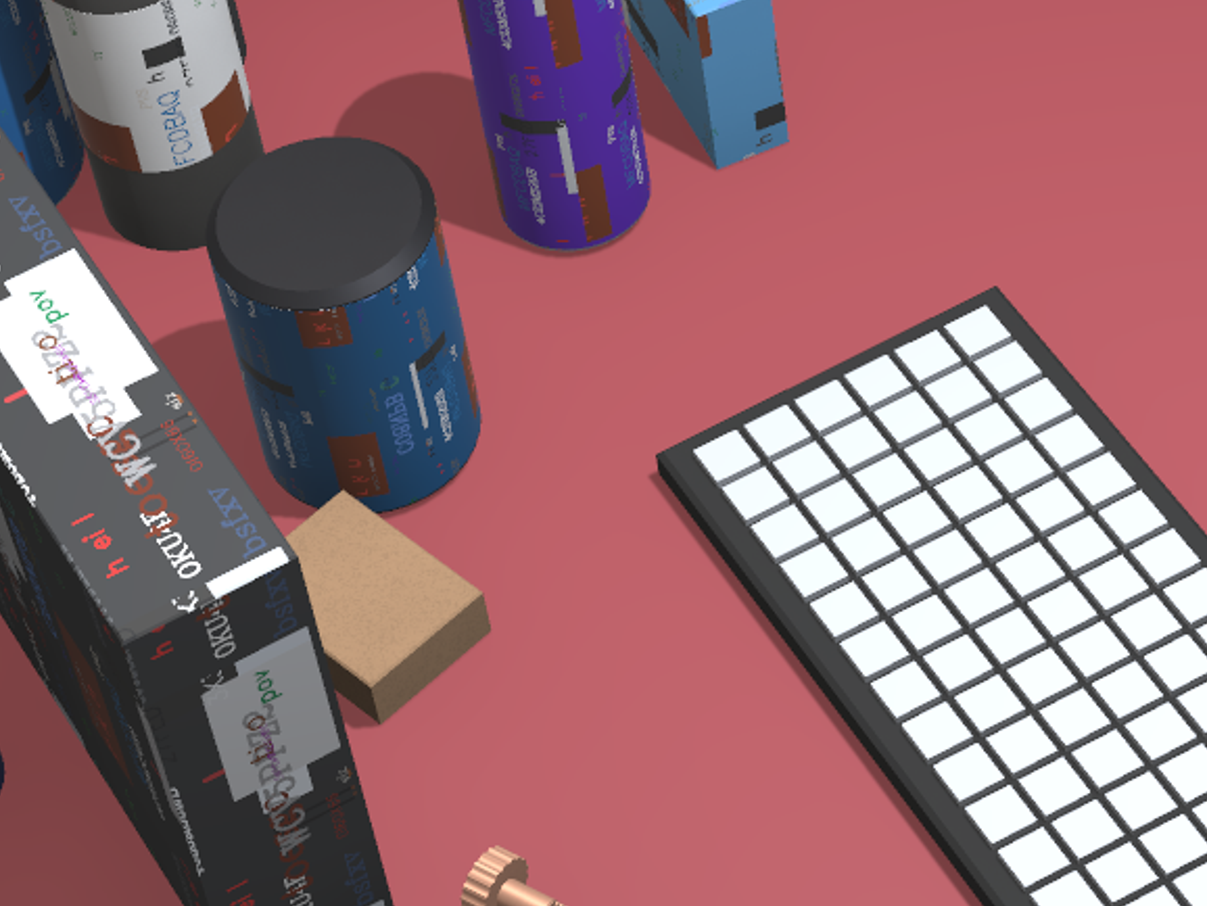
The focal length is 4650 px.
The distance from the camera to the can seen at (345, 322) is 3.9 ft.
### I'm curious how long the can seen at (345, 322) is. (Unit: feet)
0.3 ft

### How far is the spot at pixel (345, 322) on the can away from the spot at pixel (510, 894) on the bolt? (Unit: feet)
0.5 ft

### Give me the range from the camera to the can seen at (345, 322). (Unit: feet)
3.9 ft

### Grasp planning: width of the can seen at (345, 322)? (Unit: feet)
0.2 ft

